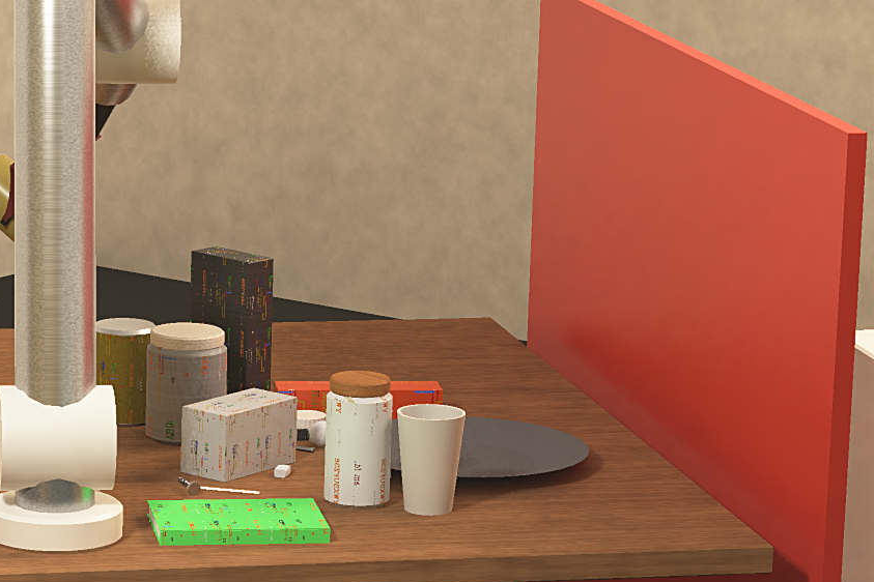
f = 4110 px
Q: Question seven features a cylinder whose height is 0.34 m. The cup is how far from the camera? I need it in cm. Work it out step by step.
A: Real size ≈ 11.9 cm
Edge pixels: (431, 404), (431, 515)
Apparent size = 515 − 404 = 111 px
Distance from the camera = focal length × real size / apparent size = 4110 × 11.9 / 111 = 440.6 cm
